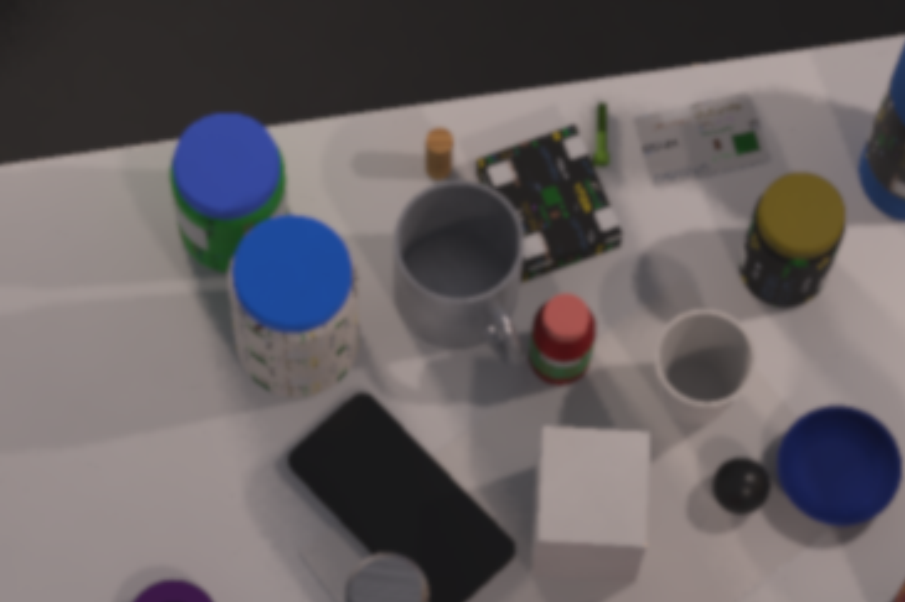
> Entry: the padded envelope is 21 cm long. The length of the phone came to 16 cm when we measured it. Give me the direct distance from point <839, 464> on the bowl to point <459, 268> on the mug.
30 cm
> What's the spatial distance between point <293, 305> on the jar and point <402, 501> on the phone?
Straight line: 19 cm.
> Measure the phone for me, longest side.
16 cm end to end.
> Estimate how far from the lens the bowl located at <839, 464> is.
Depth: 227 cm.
